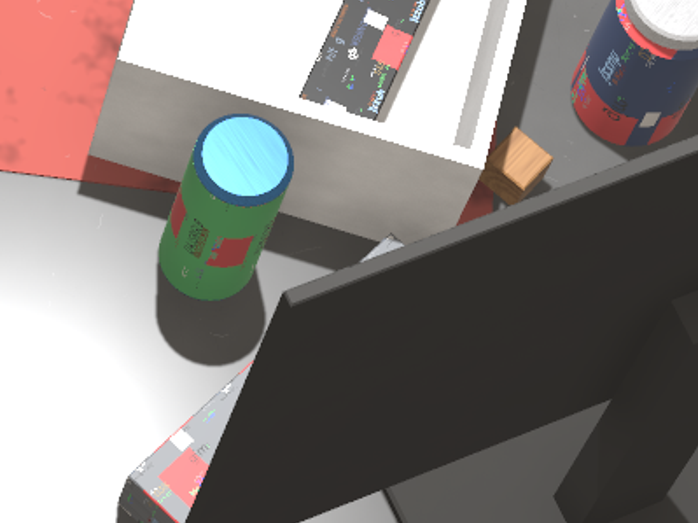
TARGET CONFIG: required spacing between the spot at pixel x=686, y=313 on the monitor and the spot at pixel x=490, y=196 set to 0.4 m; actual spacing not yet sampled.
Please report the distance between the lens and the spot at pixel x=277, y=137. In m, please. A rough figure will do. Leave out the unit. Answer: 2.7
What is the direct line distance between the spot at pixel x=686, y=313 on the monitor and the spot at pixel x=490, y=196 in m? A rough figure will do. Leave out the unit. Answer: 0.3
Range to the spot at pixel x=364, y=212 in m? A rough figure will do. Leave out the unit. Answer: 2.8
